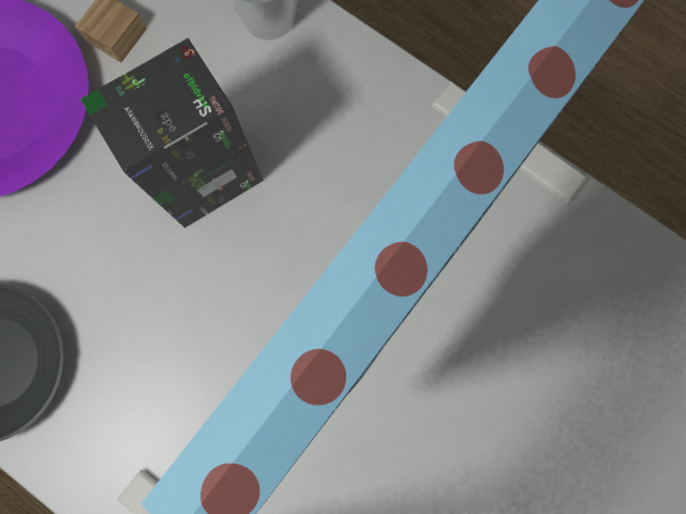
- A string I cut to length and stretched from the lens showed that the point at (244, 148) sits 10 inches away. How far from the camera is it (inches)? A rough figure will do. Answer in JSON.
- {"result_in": 10}
